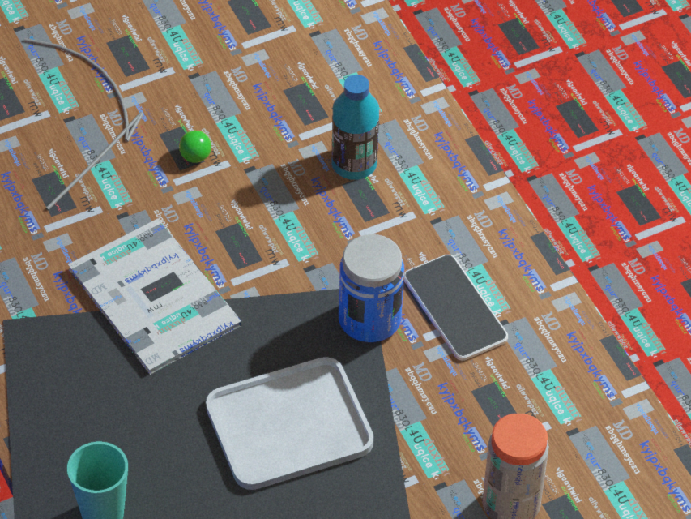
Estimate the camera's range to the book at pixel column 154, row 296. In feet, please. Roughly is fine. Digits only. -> 10
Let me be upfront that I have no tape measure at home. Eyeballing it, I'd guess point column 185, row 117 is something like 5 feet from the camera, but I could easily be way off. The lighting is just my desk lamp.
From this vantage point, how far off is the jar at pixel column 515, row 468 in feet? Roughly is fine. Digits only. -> 9
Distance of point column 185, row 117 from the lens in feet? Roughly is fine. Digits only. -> 10
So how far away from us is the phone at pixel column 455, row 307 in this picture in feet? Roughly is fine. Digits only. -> 10
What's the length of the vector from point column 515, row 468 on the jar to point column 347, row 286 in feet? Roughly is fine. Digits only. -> 1
